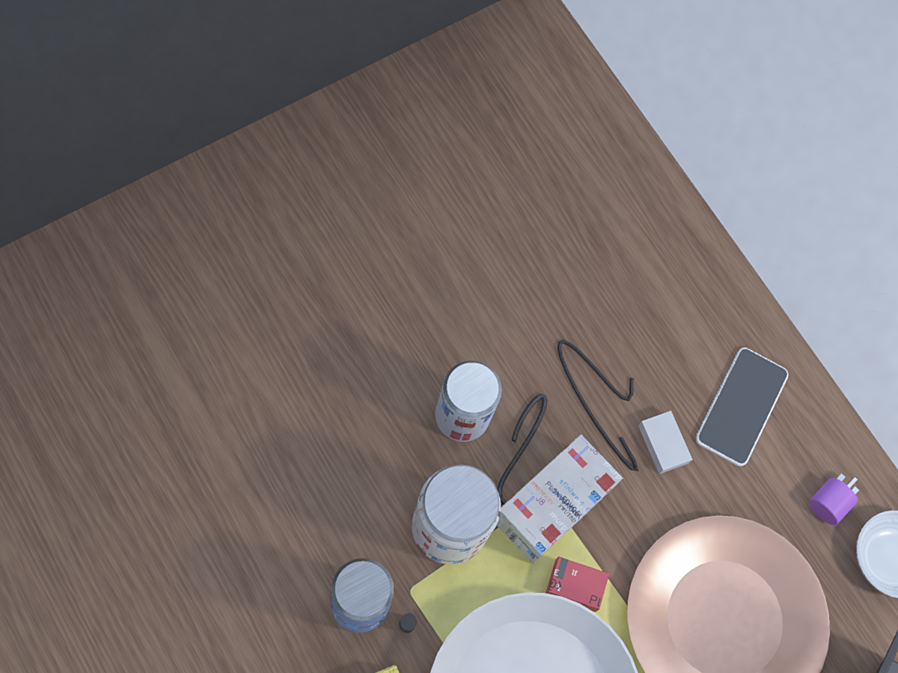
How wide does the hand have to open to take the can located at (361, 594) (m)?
approx. 0.06 m
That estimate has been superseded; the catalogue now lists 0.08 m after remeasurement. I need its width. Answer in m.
0.08 m
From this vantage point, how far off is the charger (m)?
approx. 1.93 m
